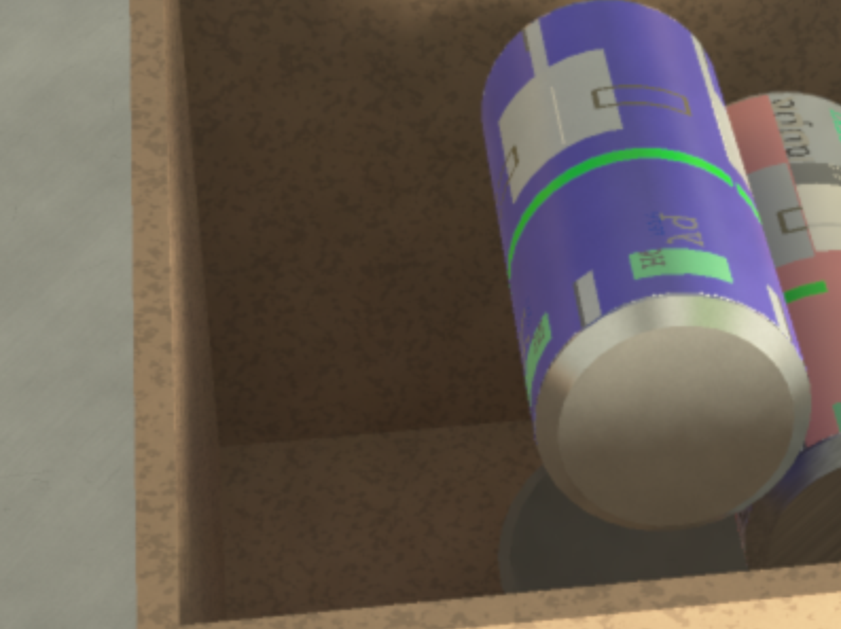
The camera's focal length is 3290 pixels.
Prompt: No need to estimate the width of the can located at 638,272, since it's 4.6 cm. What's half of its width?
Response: That would be 2.3 cm.

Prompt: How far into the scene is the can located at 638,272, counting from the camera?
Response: The camera is 55.9 cm from the can located at 638,272.

